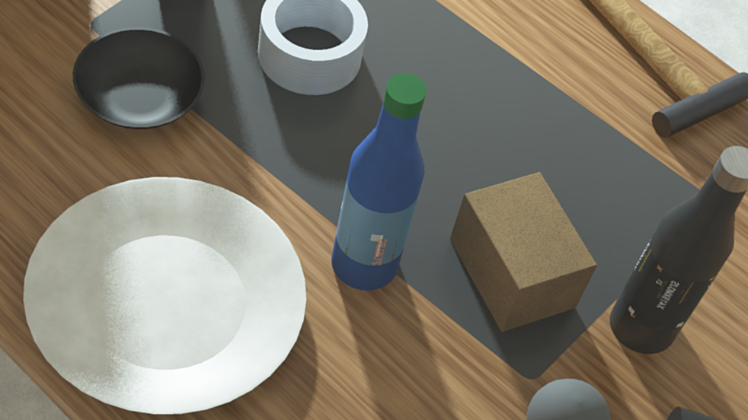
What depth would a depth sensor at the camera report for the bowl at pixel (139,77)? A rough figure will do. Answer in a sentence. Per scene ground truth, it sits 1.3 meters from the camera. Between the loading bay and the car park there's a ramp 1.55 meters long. The answer is 1.3 meters.
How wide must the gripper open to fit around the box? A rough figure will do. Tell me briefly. 0.1 meters wide.
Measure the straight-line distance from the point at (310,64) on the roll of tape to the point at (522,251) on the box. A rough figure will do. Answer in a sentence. It comes to 0.29 meters.
